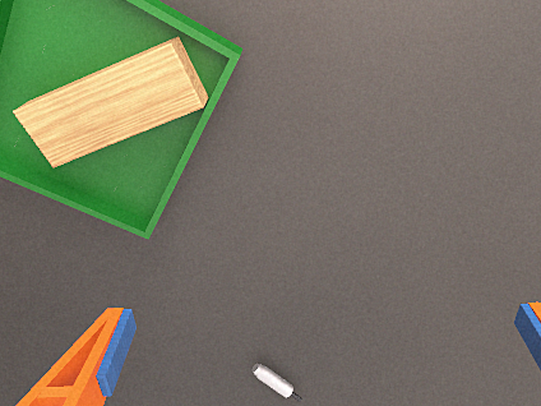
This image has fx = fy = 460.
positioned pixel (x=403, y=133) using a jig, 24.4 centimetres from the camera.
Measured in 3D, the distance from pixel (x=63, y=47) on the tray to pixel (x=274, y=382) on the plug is 24.7 centimetres.
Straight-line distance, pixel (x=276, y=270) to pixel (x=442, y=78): 14.7 centimetres.
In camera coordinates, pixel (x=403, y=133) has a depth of 24.4 centimetres.
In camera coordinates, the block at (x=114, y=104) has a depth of 21.9 centimetres.
